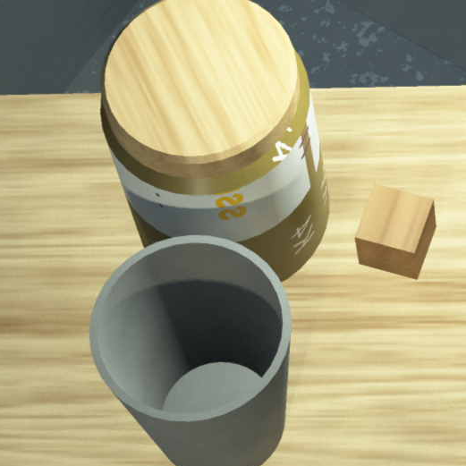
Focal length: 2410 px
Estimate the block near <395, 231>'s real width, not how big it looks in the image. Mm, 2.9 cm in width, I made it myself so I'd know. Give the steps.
Actual size = 2.9 cm (as stated)
Answer: 2.9 cm
